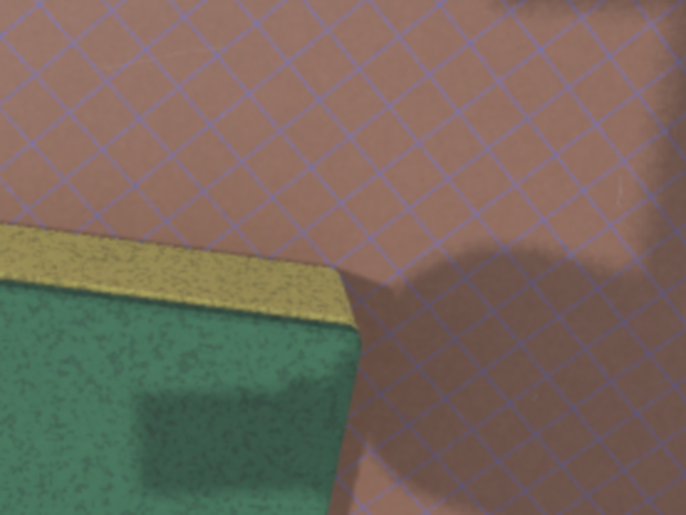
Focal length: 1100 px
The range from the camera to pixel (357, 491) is 31.4 centimeters.
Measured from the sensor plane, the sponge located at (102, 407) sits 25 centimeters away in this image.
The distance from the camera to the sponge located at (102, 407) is 25 centimeters.
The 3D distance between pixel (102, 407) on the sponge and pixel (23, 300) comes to 3.1 centimeters.
